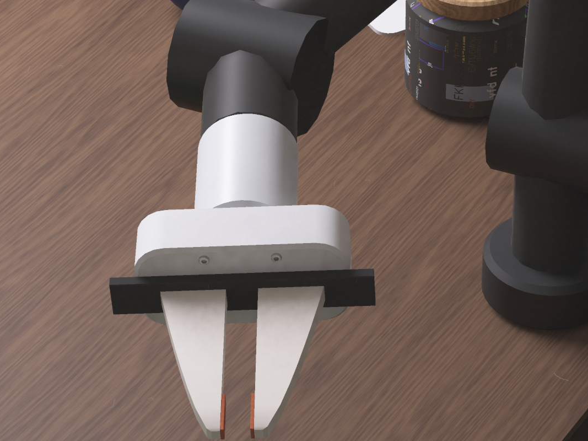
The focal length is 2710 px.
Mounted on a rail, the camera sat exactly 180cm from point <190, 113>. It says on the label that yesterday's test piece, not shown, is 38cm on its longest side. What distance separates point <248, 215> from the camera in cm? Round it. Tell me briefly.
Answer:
That's 125cm.
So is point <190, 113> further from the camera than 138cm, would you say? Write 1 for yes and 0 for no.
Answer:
1
